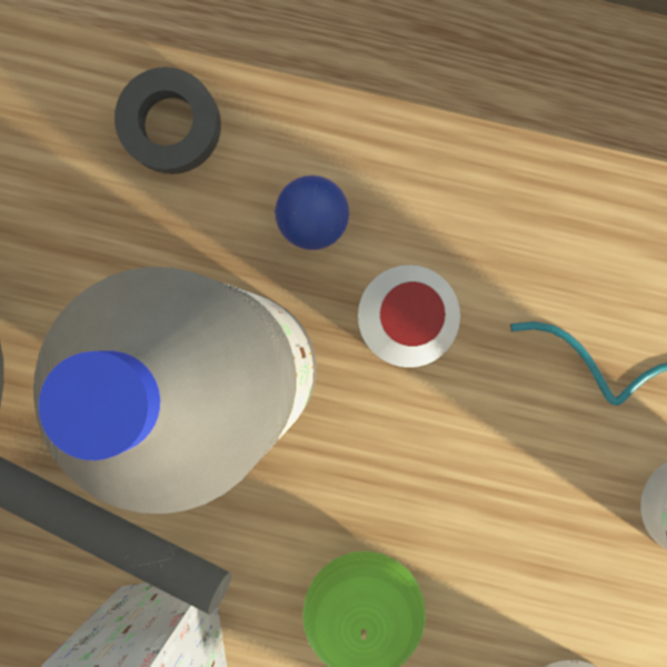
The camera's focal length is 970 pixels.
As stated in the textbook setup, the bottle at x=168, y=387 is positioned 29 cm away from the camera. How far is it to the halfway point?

14.5 cm

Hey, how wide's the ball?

4.2 cm

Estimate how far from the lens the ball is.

53.4 cm

